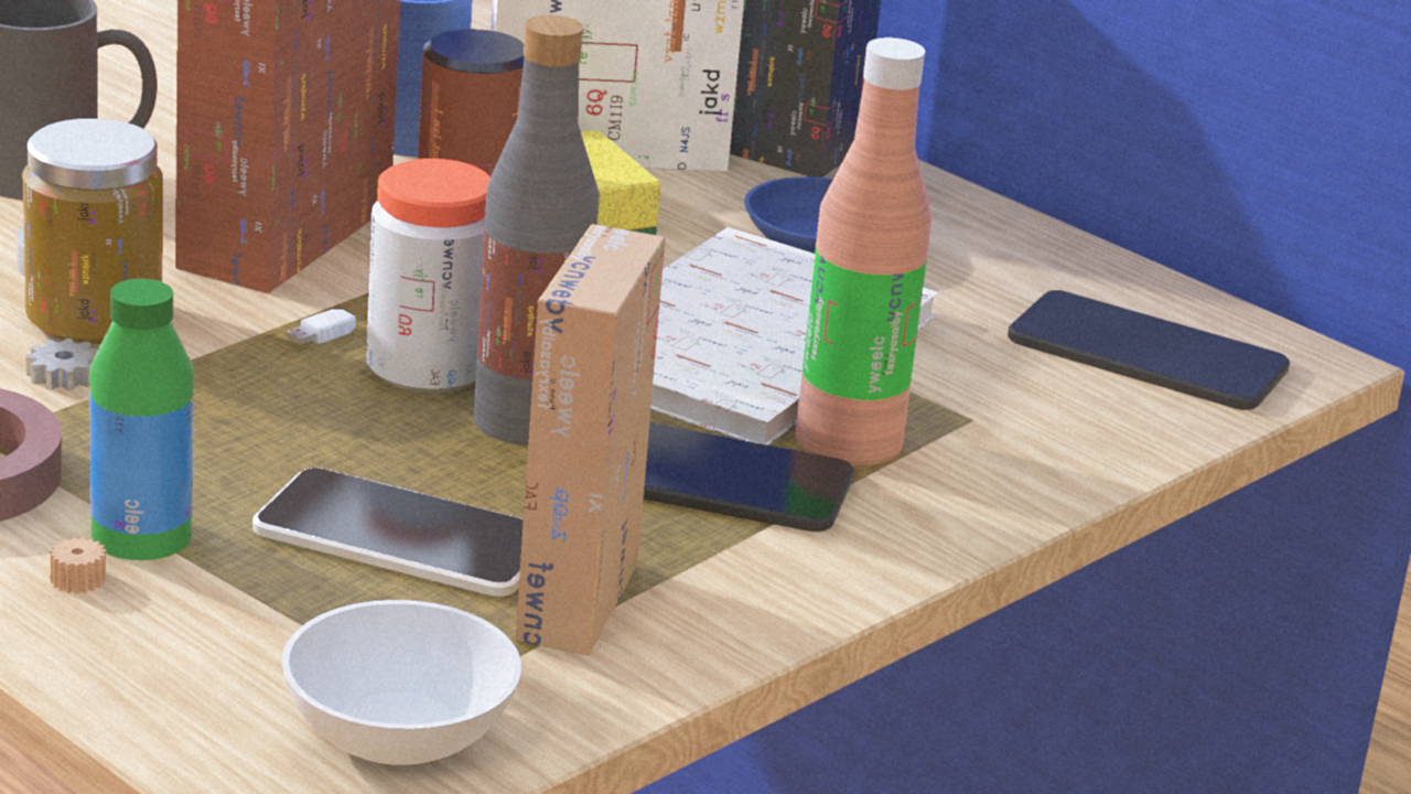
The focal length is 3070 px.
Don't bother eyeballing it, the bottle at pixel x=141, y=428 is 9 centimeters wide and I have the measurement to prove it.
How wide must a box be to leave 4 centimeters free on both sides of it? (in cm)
17 centimeters

